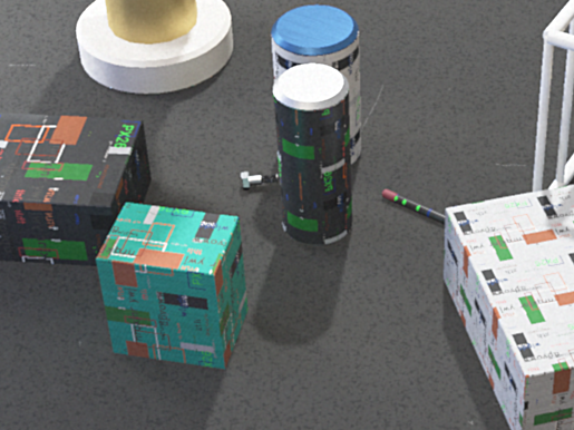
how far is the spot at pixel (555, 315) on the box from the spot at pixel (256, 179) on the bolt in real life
30.4 cm
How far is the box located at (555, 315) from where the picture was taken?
89.7 cm
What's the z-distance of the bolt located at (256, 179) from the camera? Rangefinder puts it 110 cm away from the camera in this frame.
110 cm
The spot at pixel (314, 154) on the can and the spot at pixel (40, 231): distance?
20.8 cm
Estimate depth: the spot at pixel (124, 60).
118.9 cm
